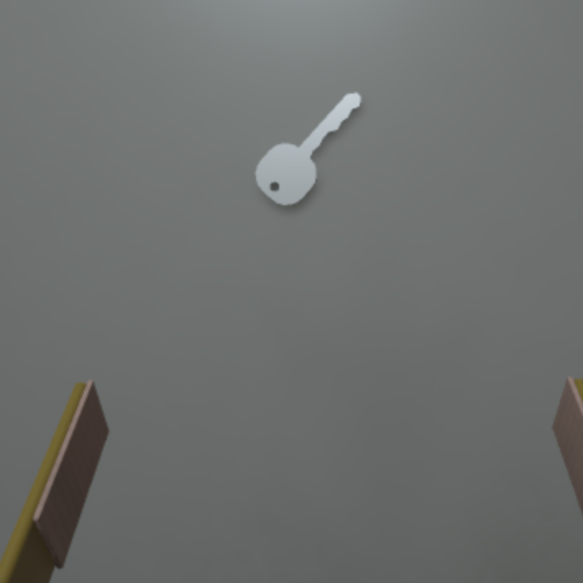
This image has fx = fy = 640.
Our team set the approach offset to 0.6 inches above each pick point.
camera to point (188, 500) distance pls 11.2 inches
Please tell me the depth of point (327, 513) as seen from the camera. 10.8 inches
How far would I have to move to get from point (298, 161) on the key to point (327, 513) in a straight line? 5.7 inches
